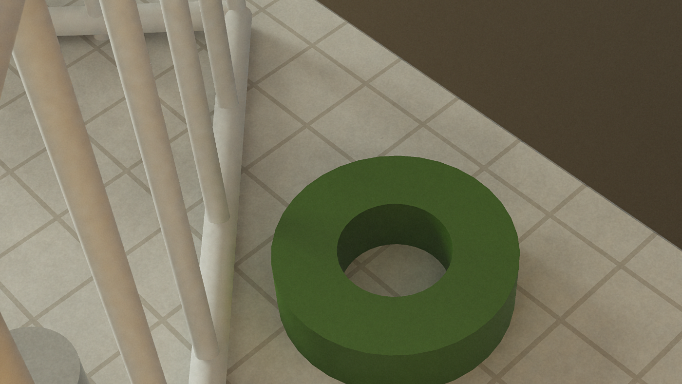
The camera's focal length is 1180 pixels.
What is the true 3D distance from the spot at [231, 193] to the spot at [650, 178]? around 48.8 centimetres
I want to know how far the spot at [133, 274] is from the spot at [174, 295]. around 1.5 centimetres
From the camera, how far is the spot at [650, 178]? around 77.9 centimetres
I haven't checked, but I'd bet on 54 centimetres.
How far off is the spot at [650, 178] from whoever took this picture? around 77.9 centimetres
